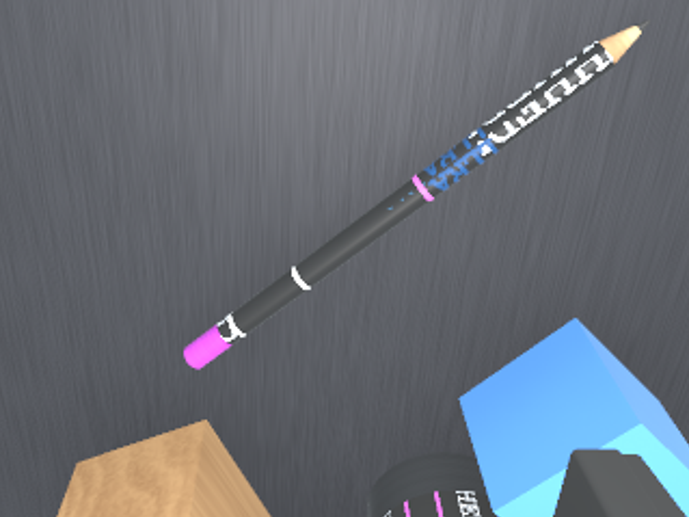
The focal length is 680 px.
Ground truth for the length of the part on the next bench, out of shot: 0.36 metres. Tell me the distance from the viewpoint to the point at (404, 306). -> About 0.191 metres.
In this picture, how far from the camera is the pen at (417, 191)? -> About 0.166 metres.
